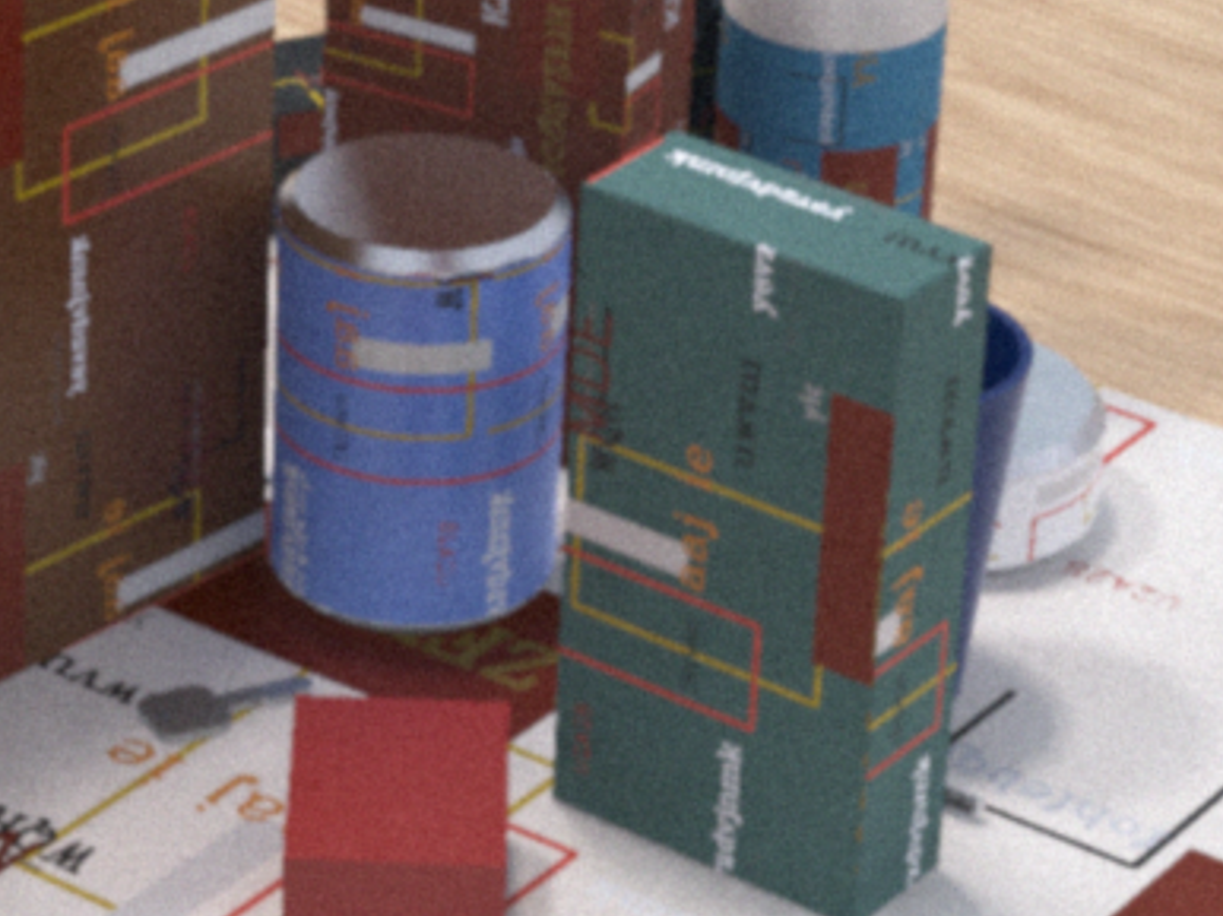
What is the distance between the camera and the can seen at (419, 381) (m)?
It's 1.44 m away.
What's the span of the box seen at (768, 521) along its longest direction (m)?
Maybe 0.17 m.
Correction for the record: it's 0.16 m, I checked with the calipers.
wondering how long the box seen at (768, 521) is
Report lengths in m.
0.16 m end to end.
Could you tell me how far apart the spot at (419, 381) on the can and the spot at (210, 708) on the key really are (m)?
I get 0.09 m.
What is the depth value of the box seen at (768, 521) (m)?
1.23 m from the camera.
